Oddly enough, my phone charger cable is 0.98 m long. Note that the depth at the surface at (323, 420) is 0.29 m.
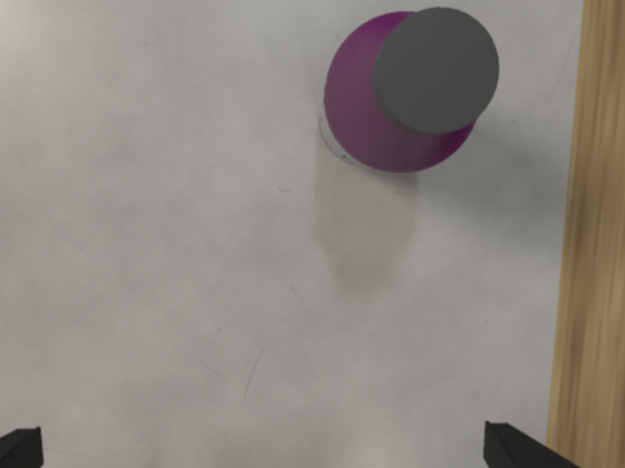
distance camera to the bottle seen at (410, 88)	0.12 m
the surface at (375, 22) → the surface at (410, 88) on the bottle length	0.05 m
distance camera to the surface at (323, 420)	0.29 m
